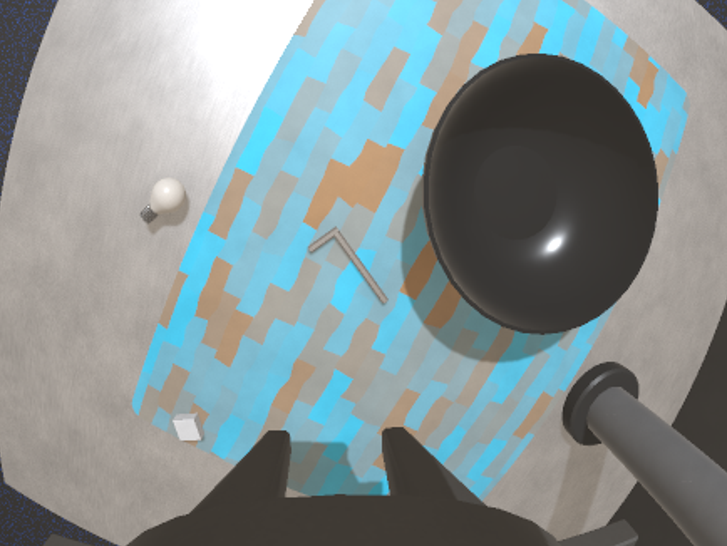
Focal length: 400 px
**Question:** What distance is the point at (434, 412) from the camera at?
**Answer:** 13.7 inches

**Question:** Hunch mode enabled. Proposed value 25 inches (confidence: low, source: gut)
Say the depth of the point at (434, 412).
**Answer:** 13.7 inches

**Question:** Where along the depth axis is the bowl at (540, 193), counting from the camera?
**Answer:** 12.2 inches

